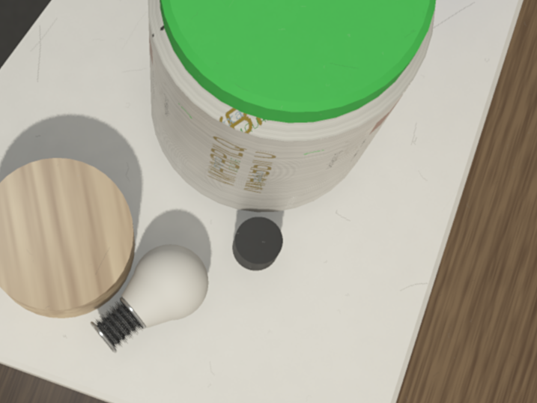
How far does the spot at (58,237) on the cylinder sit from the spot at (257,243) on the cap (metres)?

Around 0.068 meters, point to point.

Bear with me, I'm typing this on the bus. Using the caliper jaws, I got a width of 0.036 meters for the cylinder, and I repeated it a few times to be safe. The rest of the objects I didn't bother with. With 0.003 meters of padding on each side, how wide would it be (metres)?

Going by the figure you gave, it's 0.042 meters.

